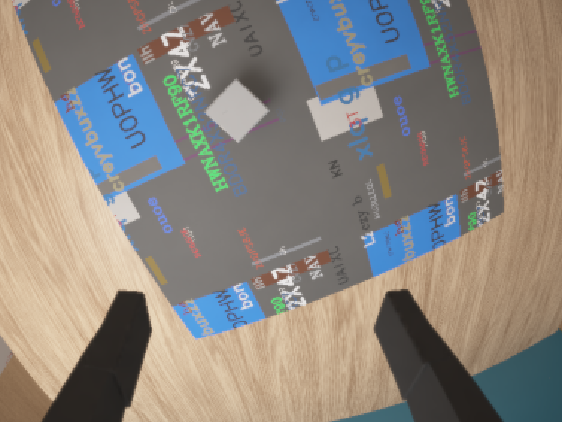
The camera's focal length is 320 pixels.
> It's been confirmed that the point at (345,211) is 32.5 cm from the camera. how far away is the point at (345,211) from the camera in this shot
32.5 cm
